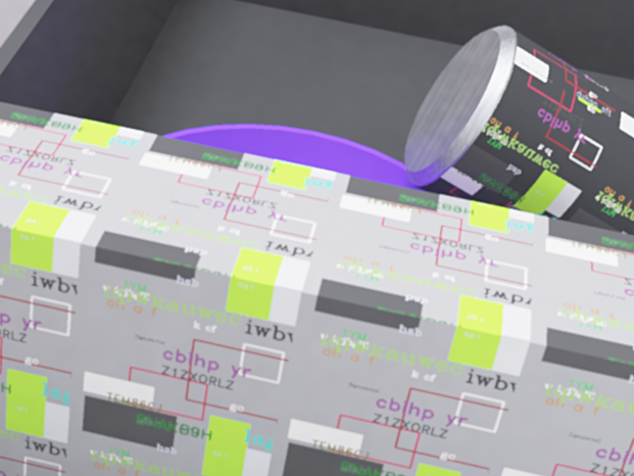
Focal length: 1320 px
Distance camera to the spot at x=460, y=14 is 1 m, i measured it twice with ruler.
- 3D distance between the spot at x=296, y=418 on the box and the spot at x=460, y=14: 0.619 m
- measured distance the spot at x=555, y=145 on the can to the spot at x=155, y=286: 0.315 m
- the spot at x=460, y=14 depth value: 1 m
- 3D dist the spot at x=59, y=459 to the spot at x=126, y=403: 0.039 m
